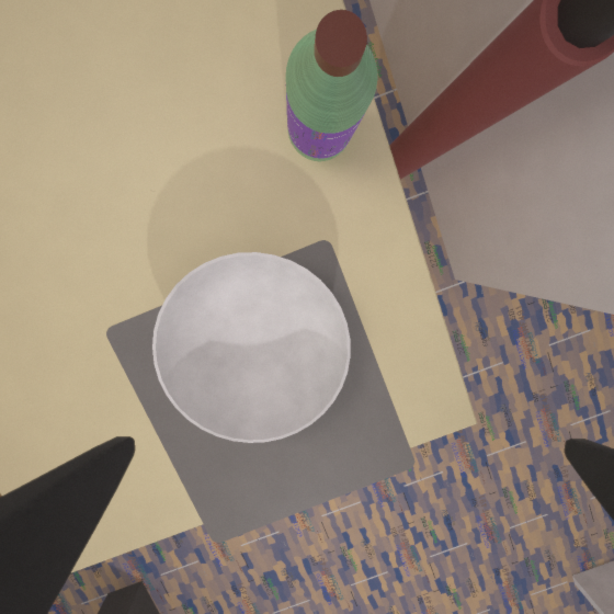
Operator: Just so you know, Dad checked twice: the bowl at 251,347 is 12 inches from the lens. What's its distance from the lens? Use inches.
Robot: 12
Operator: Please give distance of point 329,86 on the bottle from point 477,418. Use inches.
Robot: 37
